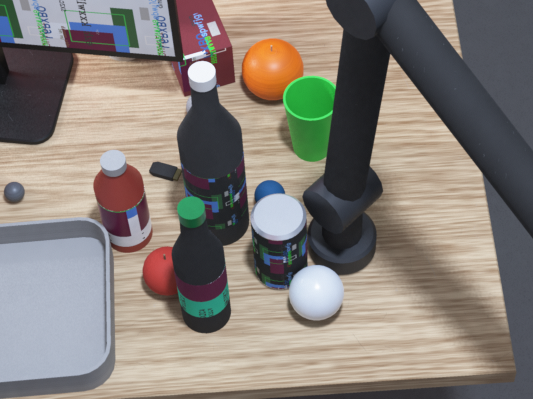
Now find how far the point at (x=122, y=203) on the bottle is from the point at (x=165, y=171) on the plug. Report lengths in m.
approximately 0.16 m
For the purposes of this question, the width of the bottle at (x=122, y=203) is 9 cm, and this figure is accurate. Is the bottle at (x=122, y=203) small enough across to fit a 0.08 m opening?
no
